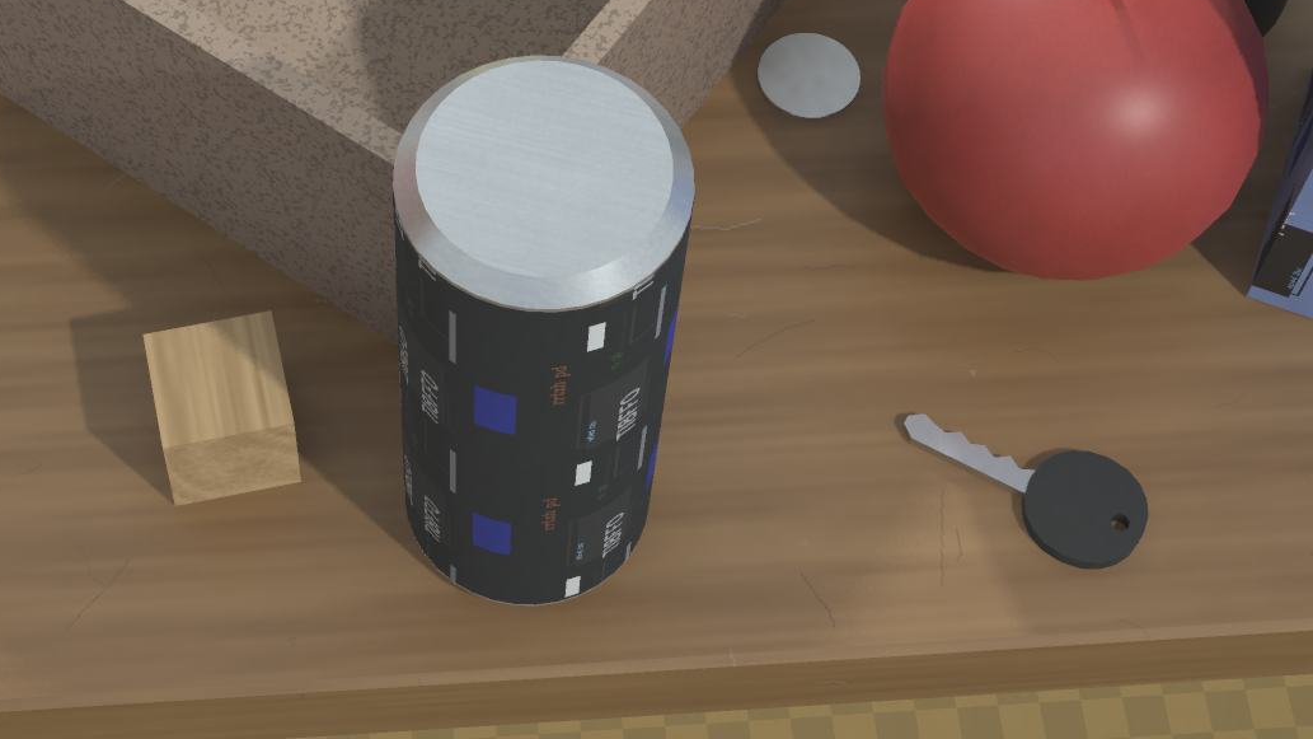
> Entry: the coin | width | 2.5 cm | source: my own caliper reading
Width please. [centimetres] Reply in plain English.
No need to estimate: it's 2.5 centimeters.
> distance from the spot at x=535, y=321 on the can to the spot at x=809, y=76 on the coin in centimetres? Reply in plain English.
I get 19.7 centimeters.
